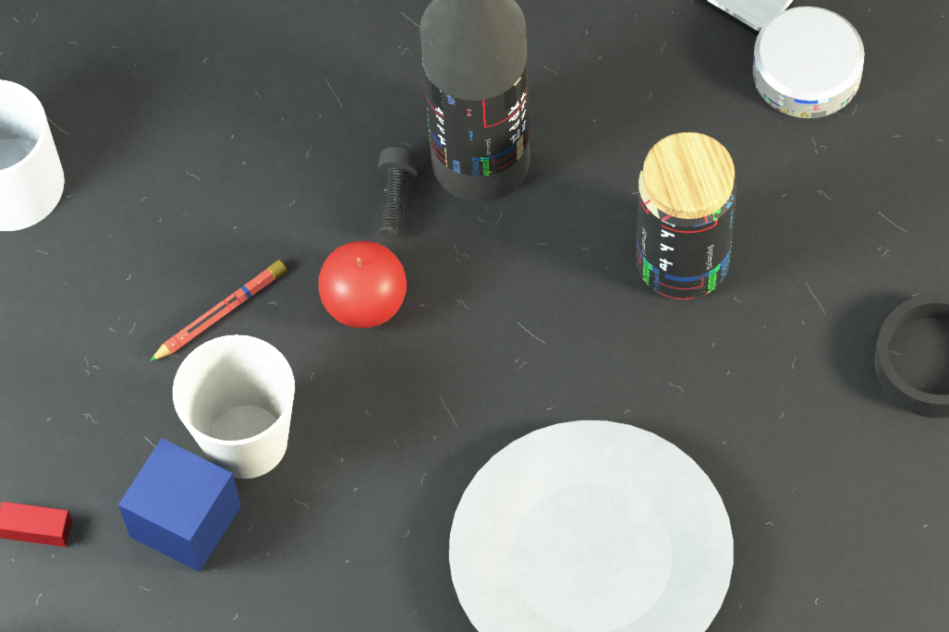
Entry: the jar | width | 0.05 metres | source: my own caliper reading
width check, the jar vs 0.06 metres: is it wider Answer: no
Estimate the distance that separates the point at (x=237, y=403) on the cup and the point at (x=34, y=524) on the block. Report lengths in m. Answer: 0.13
